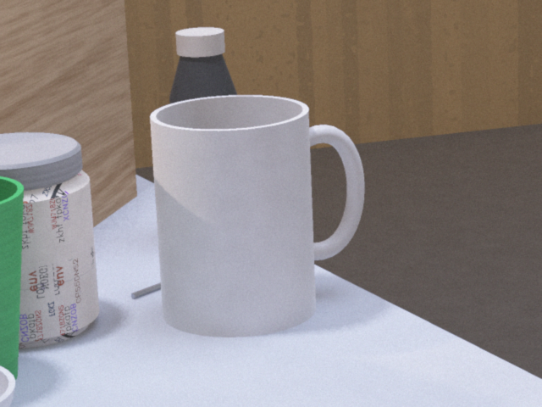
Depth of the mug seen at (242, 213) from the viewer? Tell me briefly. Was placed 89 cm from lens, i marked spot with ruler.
89 cm.
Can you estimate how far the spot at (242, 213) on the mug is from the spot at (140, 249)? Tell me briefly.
Straight line: 19.2 cm.
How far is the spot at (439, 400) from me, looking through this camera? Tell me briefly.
81.3 cm from the camera.
